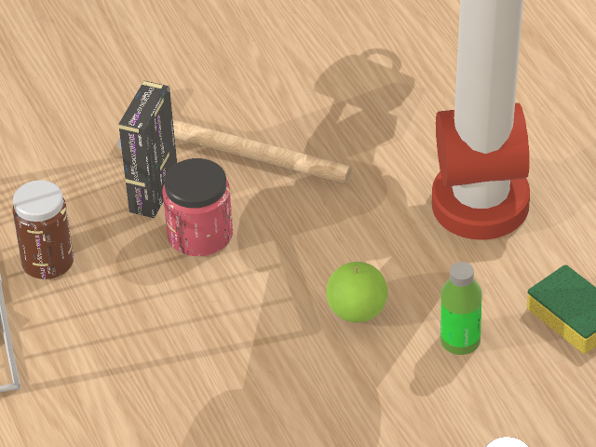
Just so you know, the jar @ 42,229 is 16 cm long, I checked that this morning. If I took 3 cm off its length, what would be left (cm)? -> 13 cm
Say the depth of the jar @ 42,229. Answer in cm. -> 381 cm
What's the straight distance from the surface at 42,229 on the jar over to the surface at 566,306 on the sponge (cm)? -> 81 cm
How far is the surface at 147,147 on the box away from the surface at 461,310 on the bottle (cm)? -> 57 cm
